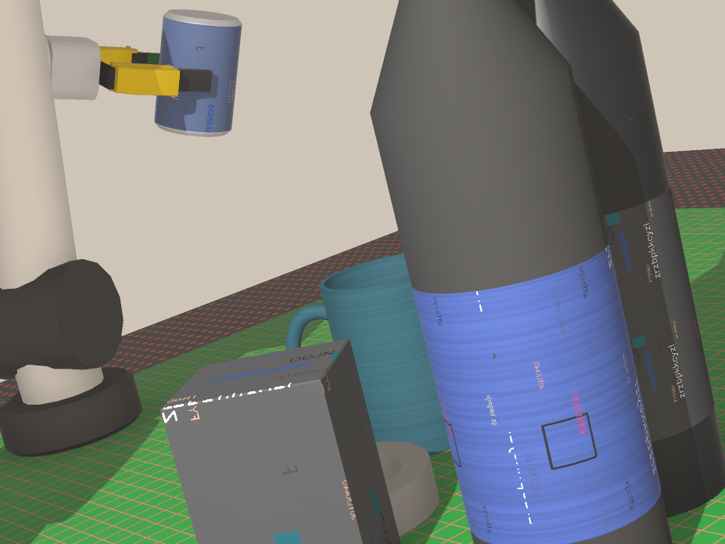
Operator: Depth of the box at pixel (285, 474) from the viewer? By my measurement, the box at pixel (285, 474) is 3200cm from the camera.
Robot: I think there's been a mix-up: it looks like 66.9cm, not 3200cm.
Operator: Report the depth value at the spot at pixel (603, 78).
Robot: Approx. 67.2cm
